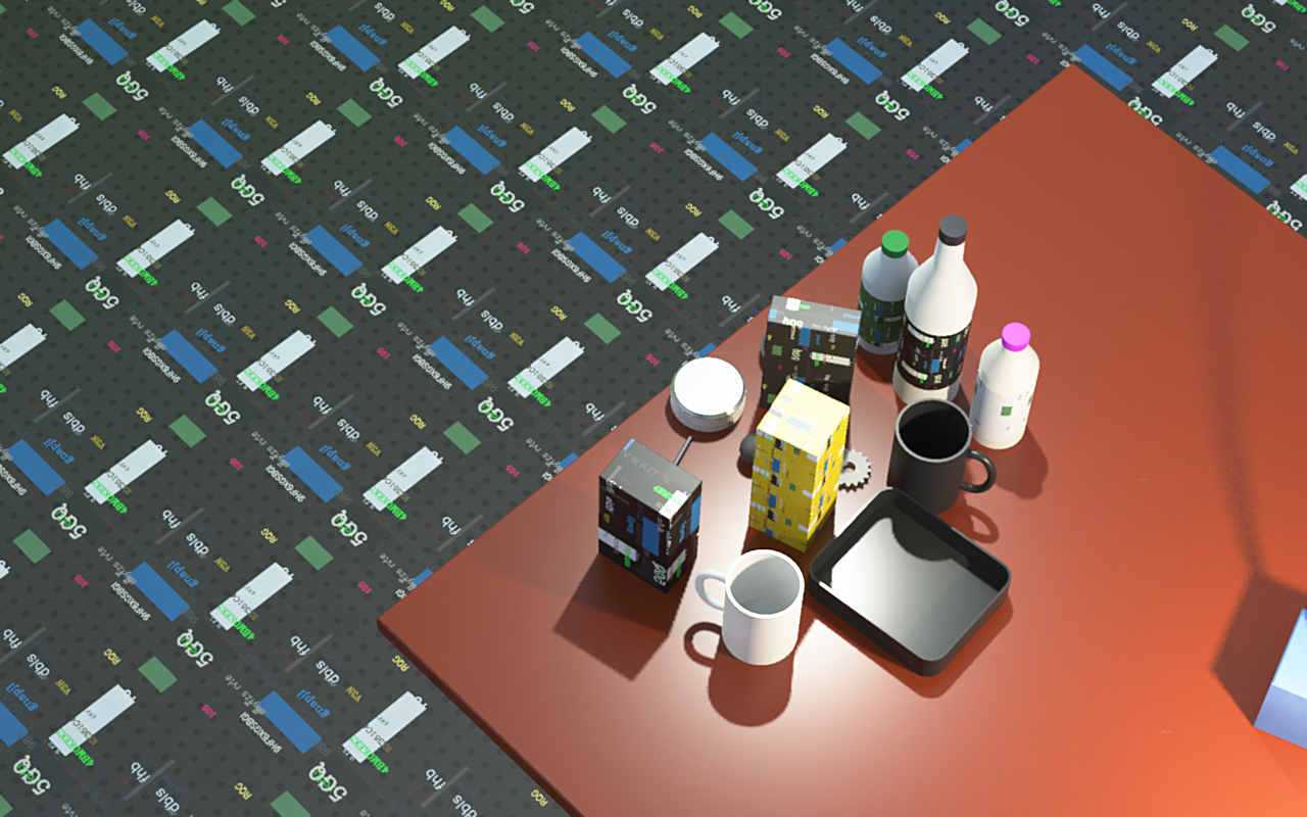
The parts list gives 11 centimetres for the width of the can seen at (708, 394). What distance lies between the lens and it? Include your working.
True size = 11.0 cm (your figure)
Edges: (671, 394), (744, 394)
Size in pixels = 744 − 671 = 73 px
Focal length ≈ 2920 px
Depth = focal length × true size / size in pixels = 2920 × 11.0 / 73 = 440.0 cm
